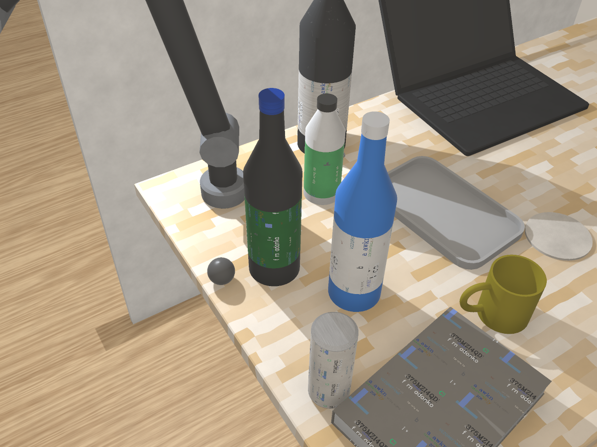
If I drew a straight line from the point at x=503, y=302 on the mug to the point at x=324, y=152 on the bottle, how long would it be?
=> 13.4 in
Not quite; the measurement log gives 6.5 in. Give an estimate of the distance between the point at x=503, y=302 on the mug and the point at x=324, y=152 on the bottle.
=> 6.5 in
